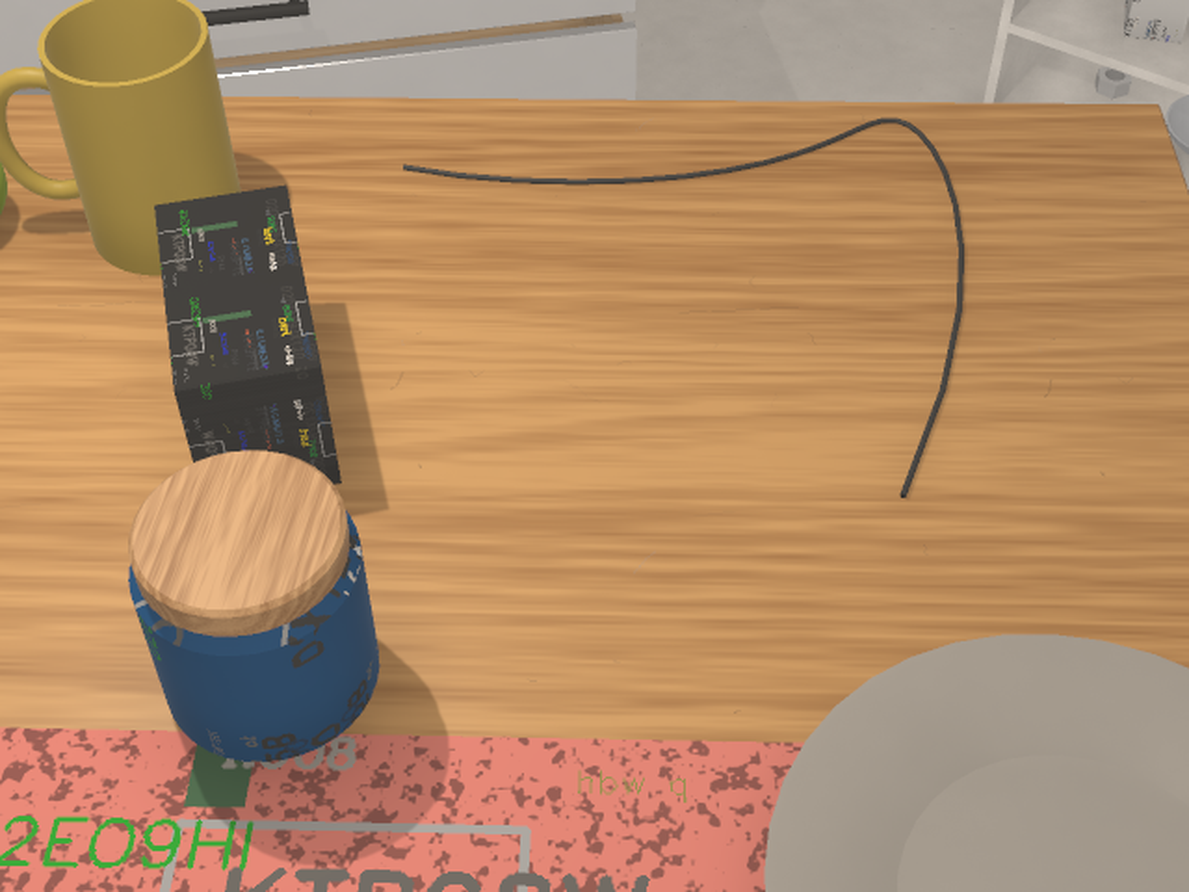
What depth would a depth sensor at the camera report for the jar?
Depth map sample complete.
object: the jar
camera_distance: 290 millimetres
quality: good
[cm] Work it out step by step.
Distance from the camera ≈ 29.0 cm (your figure)
So the depth is 29.0 cm.
